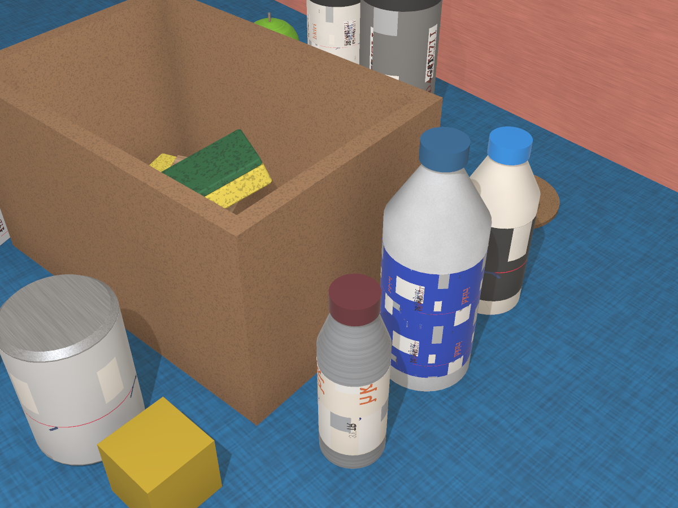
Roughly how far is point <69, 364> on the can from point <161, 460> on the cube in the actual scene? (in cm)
7.8 centimetres
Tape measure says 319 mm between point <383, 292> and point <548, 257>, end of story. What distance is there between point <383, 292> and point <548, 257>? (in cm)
31.9 centimetres
